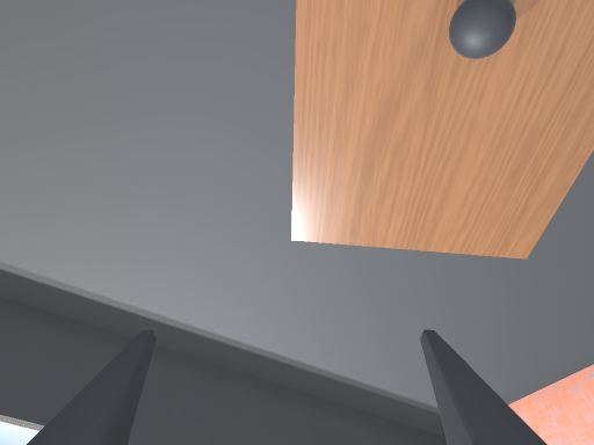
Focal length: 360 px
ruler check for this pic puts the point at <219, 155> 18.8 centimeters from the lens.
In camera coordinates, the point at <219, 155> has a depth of 18.8 centimeters.
